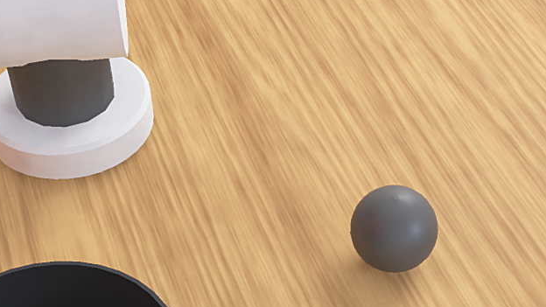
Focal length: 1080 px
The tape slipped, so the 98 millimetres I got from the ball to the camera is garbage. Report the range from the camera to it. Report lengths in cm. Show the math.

Physical size: about 6.4 cm
Opposite edges: (354, 209), (432, 248)
Apparent size = sqrt((432 - 354)^2 + (248 - 209)^2) = 87 px
Distance = focal length * physical size / apparent size = 1080 * 6.4 / 87 = 79.4 cm
